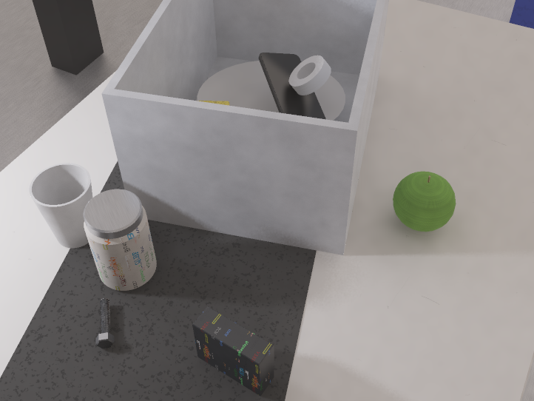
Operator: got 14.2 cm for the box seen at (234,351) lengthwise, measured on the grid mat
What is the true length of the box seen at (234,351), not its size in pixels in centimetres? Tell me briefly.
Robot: It's 14.2 cm long.
